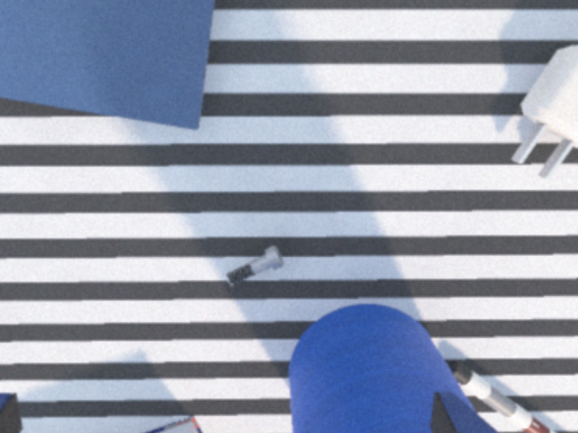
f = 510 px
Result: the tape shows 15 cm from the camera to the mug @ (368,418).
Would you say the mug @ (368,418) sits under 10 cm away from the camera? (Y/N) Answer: N
